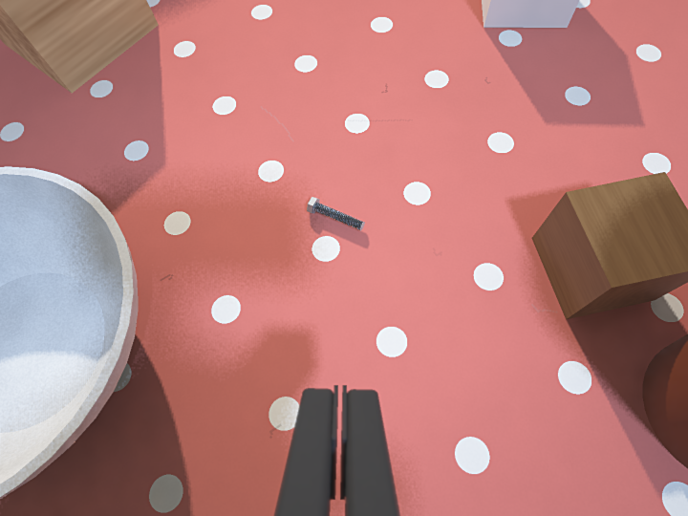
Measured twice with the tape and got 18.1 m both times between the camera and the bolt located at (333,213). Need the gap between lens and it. It looks closer to 18.1 centimeters, so I'd double-check that 18.1 m.
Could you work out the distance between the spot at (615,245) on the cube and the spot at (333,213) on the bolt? 9.8 centimeters
